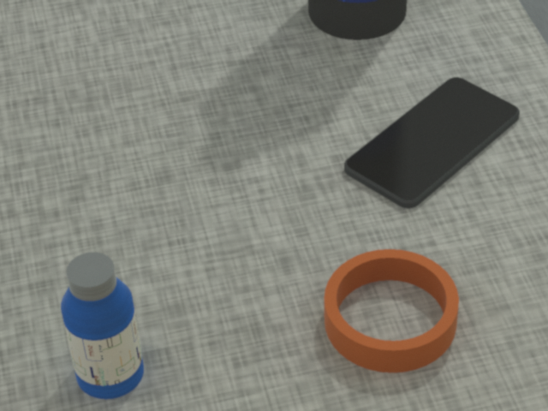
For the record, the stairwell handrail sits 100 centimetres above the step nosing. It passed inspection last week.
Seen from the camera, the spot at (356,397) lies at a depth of 89.5 centimetres.
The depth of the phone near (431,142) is 106 centimetres.
